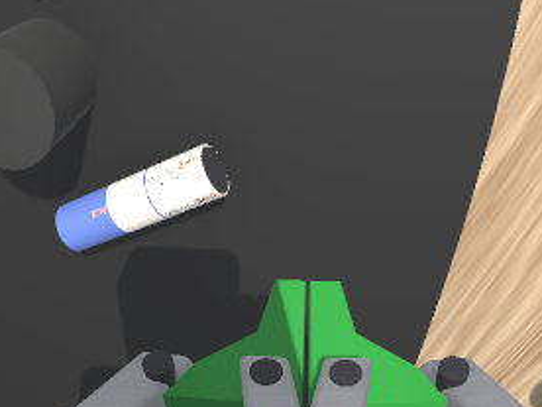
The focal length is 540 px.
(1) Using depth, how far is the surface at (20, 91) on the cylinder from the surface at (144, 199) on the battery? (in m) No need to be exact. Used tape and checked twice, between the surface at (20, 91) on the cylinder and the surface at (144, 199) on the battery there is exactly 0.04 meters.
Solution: 0.04 meters
